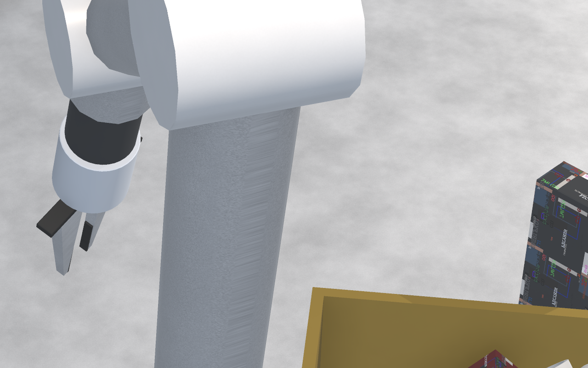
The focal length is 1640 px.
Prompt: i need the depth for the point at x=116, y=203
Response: The camera is 118 cm from the point at x=116, y=203.

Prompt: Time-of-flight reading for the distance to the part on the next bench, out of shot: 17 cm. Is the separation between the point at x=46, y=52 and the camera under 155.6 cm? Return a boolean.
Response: False

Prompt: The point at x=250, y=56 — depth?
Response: Approximately 69.4 cm.

